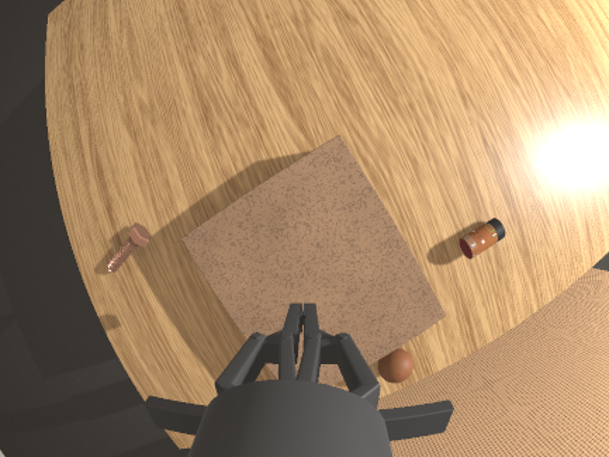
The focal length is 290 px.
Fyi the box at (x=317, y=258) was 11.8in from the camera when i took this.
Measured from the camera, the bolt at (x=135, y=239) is 13.2in away.
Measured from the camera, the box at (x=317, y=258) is 11.8in away.
